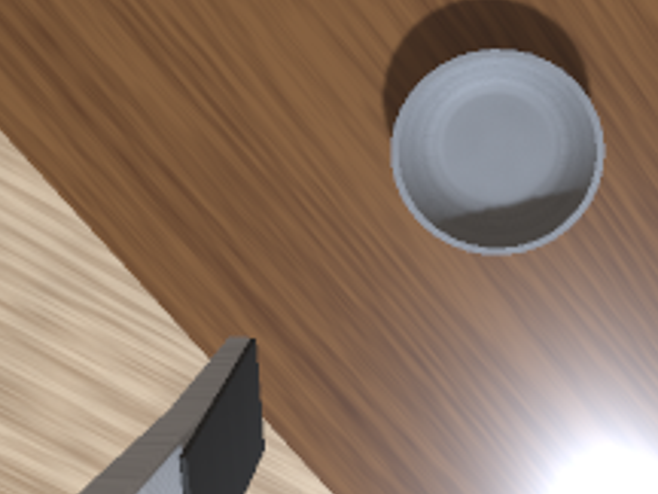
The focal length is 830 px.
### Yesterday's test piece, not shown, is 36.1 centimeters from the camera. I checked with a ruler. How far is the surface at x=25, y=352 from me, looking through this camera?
41.3 centimeters

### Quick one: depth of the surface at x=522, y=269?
35.7 centimeters

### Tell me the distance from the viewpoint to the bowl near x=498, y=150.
33.5 centimeters

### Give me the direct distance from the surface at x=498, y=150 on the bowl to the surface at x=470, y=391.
11.5 centimeters

